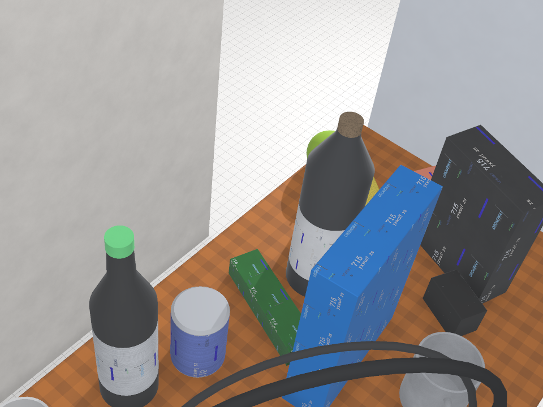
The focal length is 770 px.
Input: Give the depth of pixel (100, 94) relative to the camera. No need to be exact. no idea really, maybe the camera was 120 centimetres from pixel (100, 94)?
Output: 134 centimetres
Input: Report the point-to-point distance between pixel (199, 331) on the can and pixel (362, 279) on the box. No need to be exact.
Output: 24 centimetres
